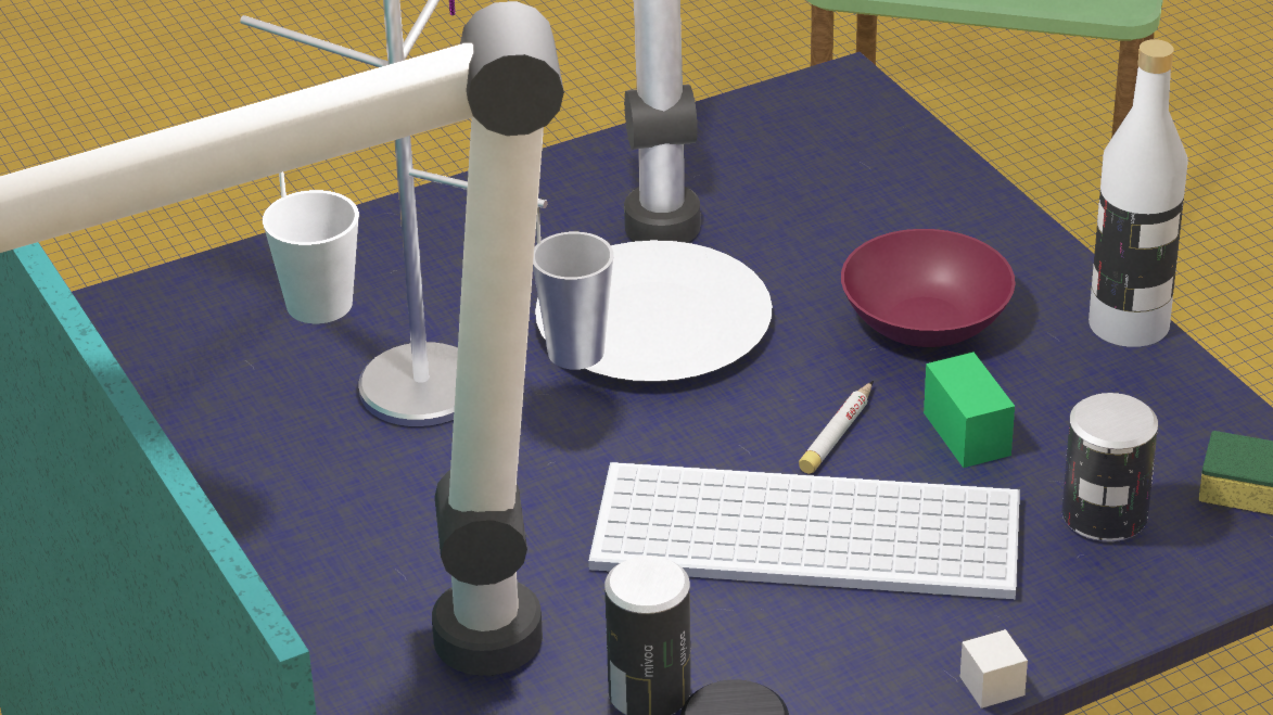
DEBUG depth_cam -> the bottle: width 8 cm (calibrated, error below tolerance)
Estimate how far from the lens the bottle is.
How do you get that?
True size = 8.0 cm (your figure)
Opposite edges: (1100, 188), (1182, 197)
Size in pixels = sqrt((1182 - 1100)^2 + (197 - 188)^2) = 82 px
Focal length: about 2920 px
Distance from the camera = focal length * true size / size in pixels = 2920 * 8.0 / 82 = 284.9 cm
